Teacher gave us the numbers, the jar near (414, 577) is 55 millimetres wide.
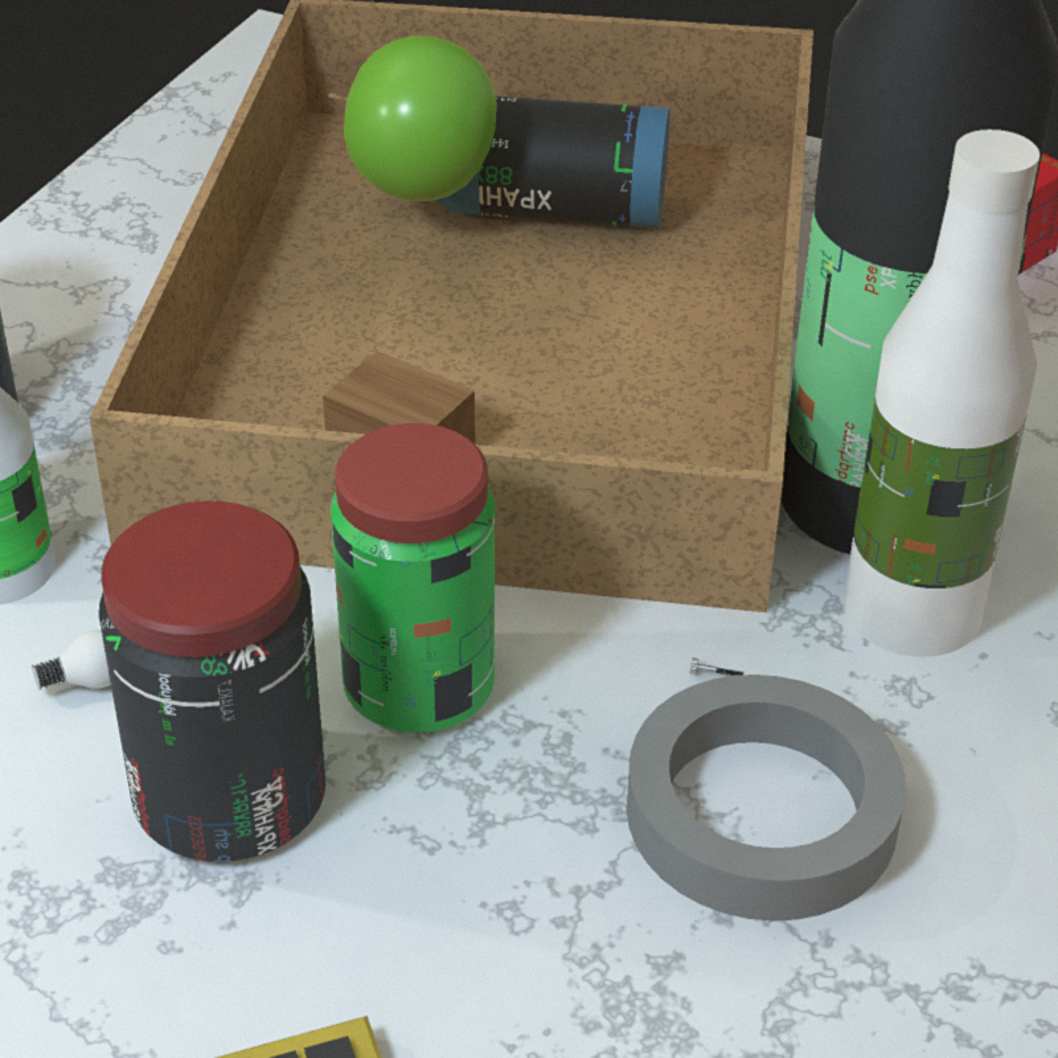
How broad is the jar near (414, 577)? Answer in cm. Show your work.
Physical span ≈ 5.5 cm, as given
Answer: 5.5 cm
